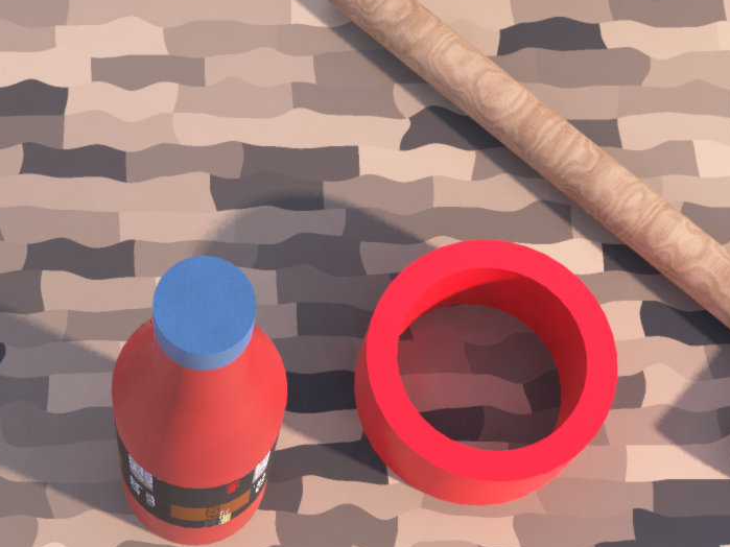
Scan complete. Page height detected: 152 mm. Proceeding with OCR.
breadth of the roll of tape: 109 mm
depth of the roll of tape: 715 mm
